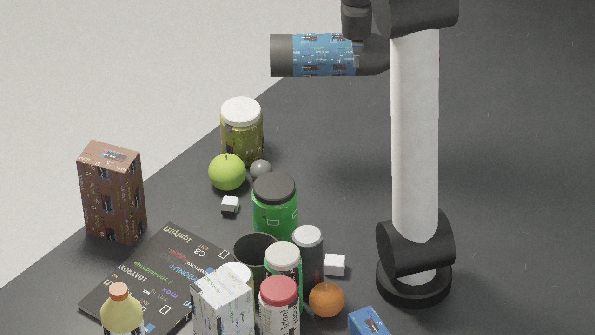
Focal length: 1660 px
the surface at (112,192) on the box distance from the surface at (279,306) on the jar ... 1.3ft
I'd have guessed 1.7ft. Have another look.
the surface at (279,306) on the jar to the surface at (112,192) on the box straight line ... 1.3ft
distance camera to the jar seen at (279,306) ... 8.9ft
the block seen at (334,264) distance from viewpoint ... 9.5ft
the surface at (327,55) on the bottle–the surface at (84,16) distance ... 5.8ft
